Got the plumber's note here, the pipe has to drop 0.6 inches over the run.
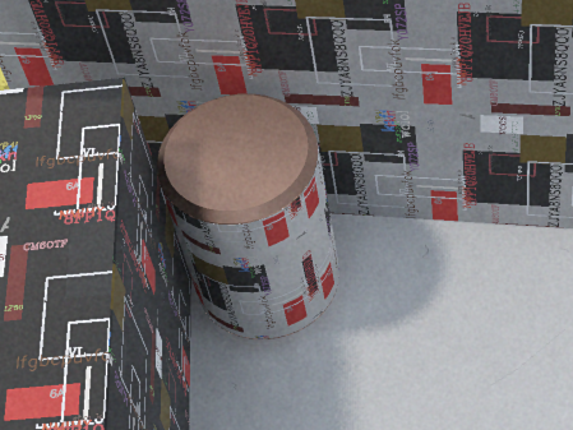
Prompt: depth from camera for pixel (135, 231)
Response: approximately 23.5 inches

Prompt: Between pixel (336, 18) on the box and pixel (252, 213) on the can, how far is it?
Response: approximately 3.7 inches

